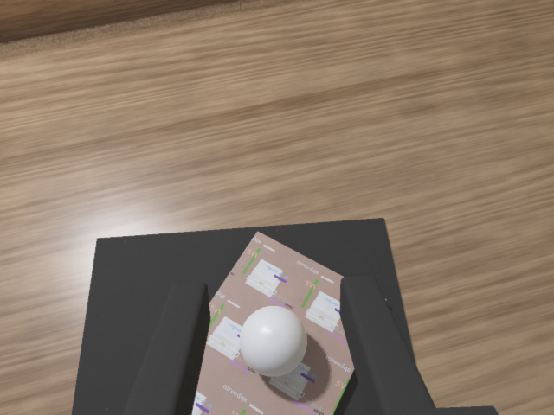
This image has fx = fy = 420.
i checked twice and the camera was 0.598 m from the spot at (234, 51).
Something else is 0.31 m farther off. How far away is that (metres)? Going by the figure you gave, it's 0.908 m.
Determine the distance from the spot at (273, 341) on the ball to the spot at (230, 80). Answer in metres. The direct distance between the spot at (273, 341) on the ball and the spot at (230, 80) works out to 0.369 m.
